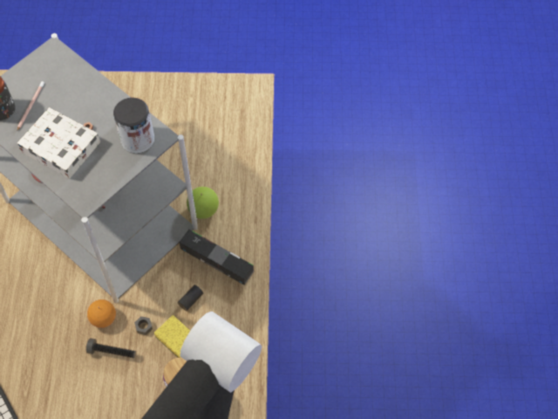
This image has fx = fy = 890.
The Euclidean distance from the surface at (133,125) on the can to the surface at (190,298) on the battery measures 53 cm.
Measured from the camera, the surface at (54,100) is 200 cm away.
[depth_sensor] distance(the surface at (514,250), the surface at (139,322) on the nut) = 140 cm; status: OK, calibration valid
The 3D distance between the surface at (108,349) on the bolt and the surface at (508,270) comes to 144 cm.
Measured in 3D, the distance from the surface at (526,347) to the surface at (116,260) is 136 cm.
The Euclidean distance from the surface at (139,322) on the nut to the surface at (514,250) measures 140 cm.
